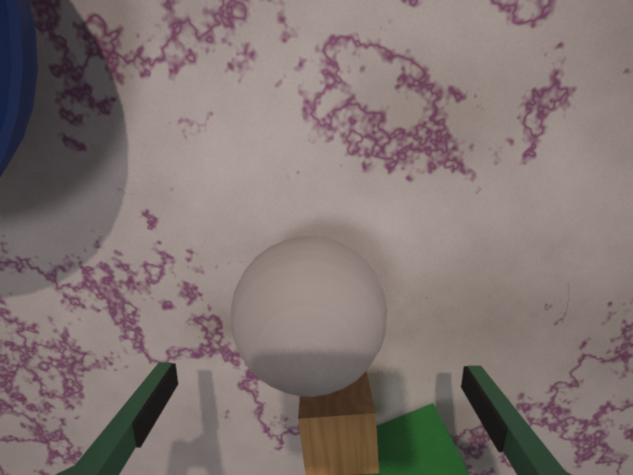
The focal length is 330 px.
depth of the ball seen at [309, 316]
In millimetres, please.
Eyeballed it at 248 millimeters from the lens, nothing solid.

94 mm

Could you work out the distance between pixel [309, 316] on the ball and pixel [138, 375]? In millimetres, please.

121 mm

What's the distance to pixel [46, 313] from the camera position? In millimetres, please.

154 mm

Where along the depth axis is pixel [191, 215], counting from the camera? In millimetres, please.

141 mm

